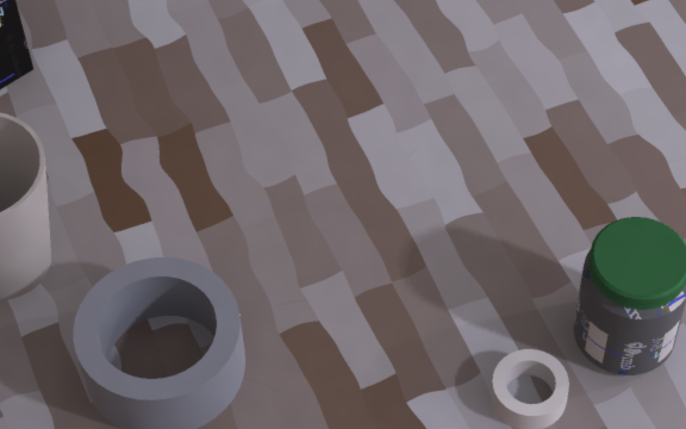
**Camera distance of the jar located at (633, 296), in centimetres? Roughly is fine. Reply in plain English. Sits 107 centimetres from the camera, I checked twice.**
The stated value is 107 centimetres.

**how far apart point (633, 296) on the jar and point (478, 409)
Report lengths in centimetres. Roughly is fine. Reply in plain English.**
14 centimetres

